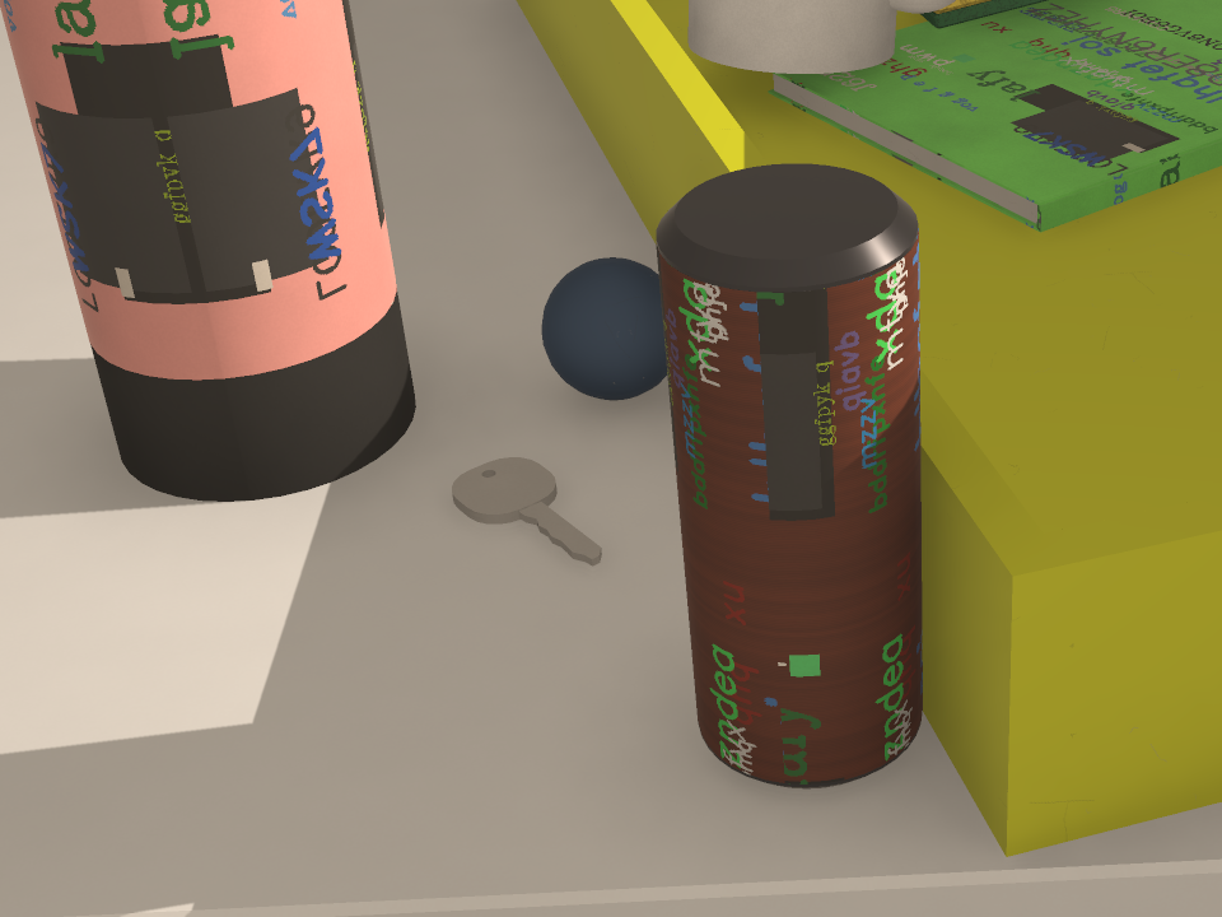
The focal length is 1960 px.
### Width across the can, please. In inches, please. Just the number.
2

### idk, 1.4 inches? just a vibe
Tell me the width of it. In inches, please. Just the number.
2

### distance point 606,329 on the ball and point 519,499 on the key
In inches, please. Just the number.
2.3

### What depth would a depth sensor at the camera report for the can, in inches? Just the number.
15.5

